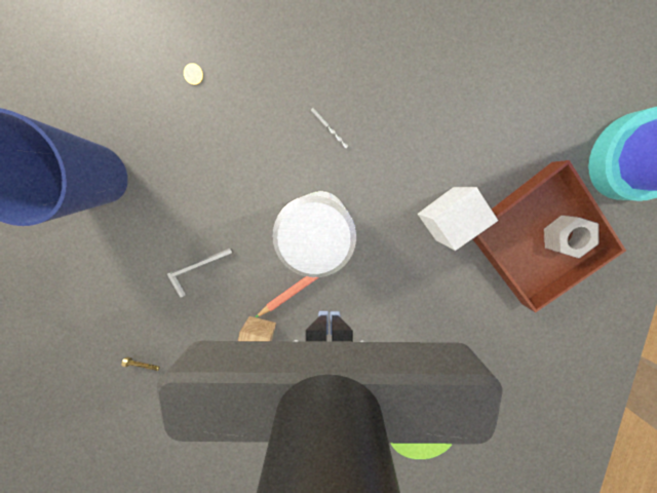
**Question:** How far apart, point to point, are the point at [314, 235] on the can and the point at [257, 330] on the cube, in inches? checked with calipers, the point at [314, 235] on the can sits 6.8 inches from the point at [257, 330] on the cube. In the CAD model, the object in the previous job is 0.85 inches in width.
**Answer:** 6.8 inches

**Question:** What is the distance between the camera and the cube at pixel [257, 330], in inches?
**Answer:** 10.7 inches

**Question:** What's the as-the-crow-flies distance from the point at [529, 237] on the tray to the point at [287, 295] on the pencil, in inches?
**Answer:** 10.3 inches

